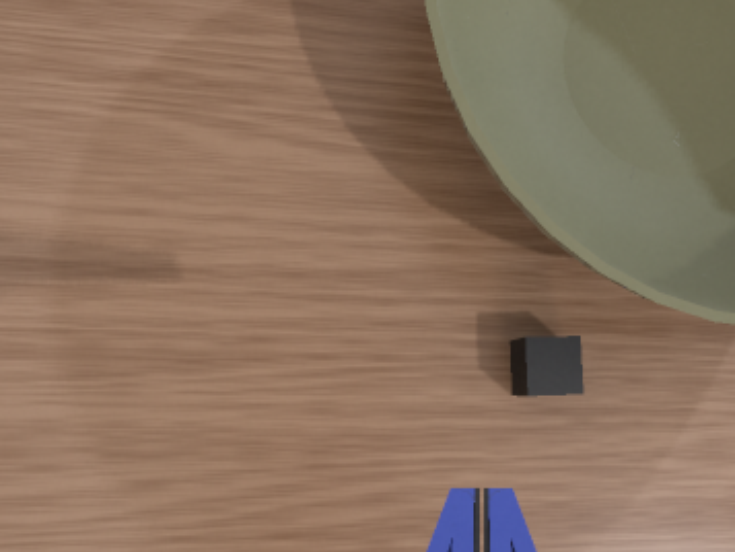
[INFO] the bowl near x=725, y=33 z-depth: 25.2 centimetres
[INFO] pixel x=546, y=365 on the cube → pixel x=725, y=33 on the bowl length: 14.4 centimetres
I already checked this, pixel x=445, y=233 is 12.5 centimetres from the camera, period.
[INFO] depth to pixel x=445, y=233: 12.5 centimetres
